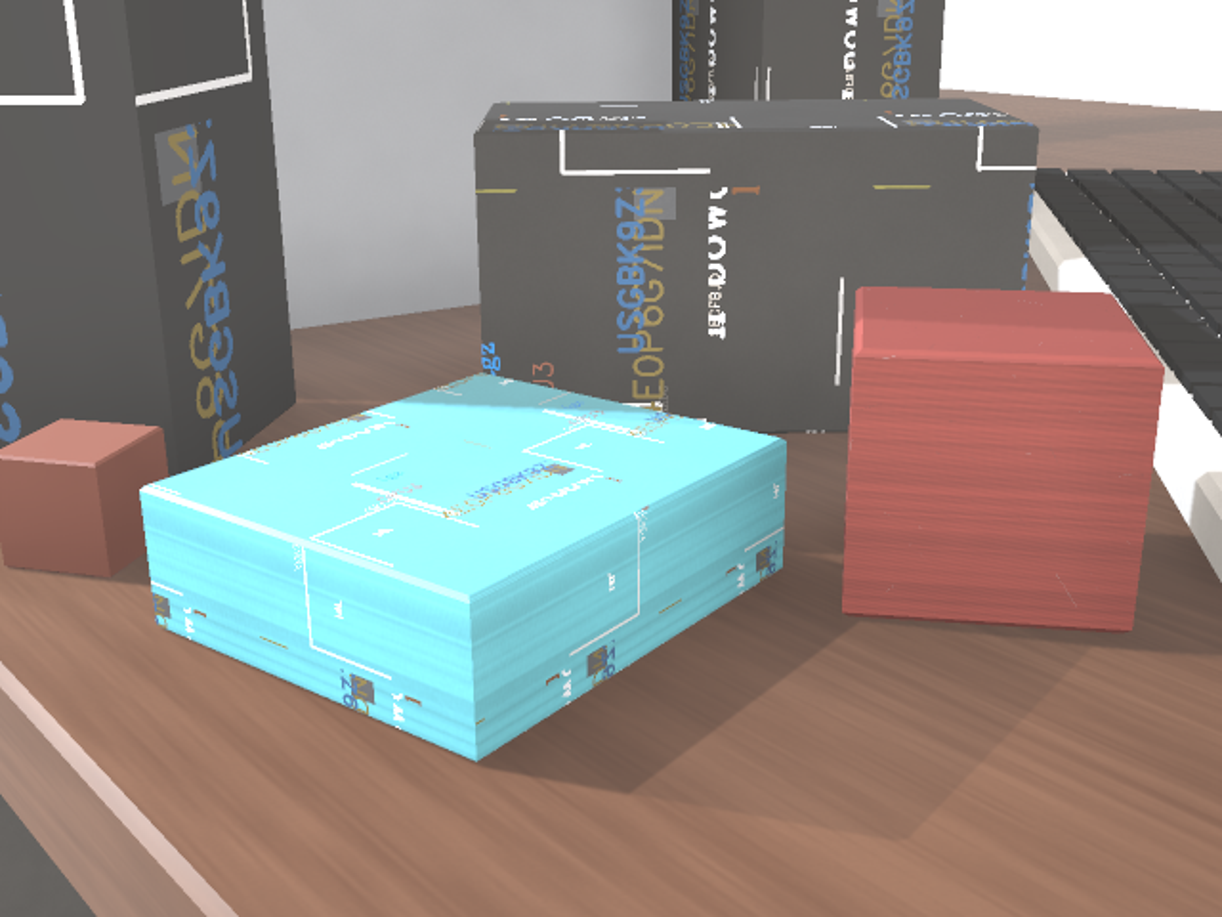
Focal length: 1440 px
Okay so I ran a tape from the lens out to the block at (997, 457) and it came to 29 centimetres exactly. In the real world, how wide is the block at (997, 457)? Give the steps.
Distance = 29.0 cm (given)
Edge pixels: (847, 449), (1153, 465)
Size in the image = √((1153 − 847)² + (465 − 449)²) = 306 px
Physical size = distance × size in the image / focal length = 29.0 × 306 / 1440 = 6.2 cm
